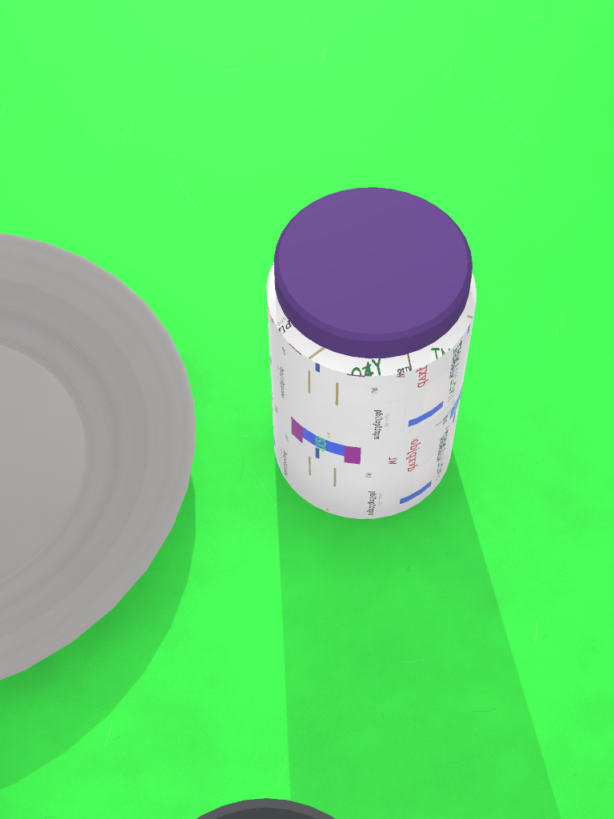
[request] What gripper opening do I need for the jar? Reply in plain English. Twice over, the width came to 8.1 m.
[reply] I think there's been a mix-up: it looks like 8.1 cm, not 8.1 m.
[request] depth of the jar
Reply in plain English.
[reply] I'd estimate 49.7 cm.
